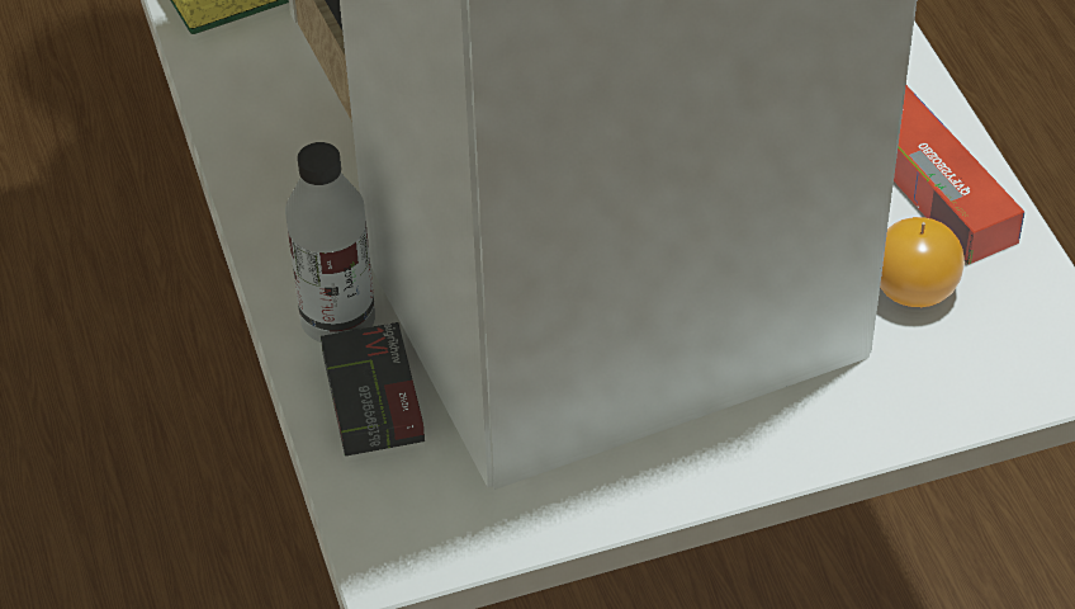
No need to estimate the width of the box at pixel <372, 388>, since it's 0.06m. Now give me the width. 0.06m.
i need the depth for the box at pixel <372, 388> 1.79m.
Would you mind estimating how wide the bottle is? 0.06m.
